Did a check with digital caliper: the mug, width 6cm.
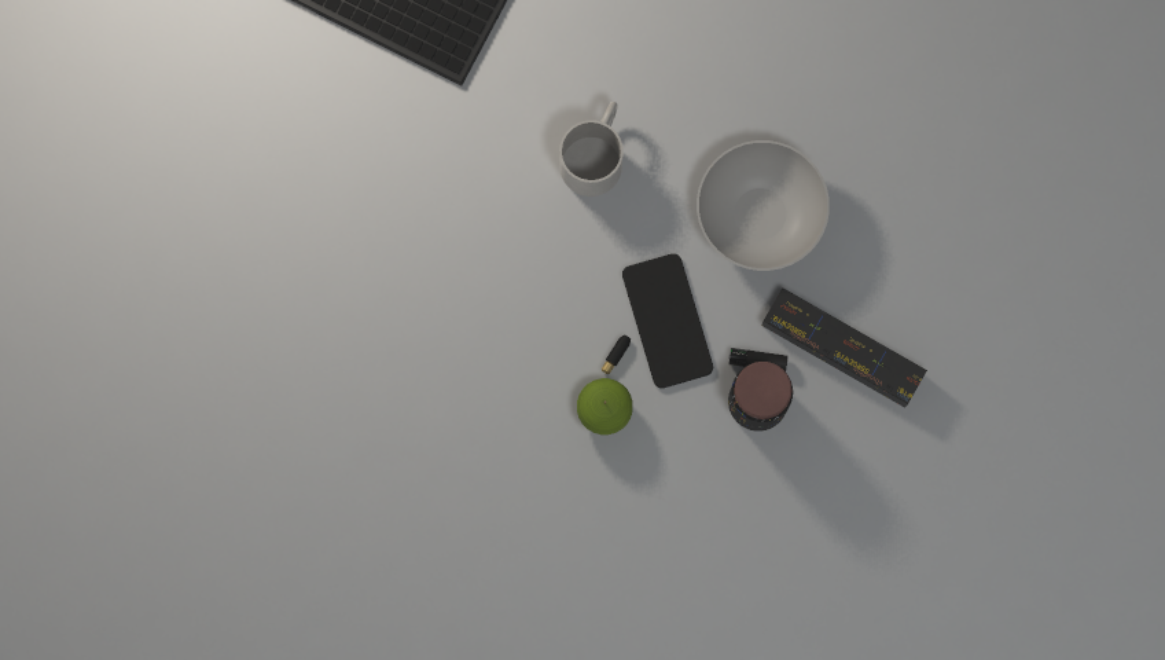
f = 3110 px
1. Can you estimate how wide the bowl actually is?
12cm wide.
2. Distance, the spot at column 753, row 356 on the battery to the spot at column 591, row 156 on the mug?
Straight line: 25cm.
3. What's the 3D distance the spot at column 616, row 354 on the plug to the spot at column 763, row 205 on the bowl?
It comes to 20cm.
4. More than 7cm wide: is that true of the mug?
No
